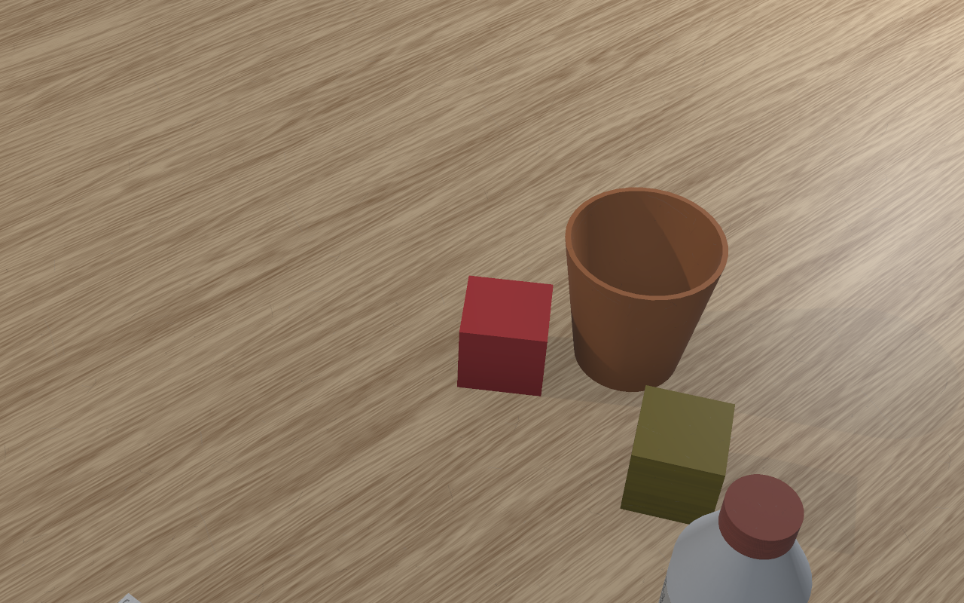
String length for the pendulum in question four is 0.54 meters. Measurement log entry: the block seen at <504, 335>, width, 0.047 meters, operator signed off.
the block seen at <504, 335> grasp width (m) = 0.047
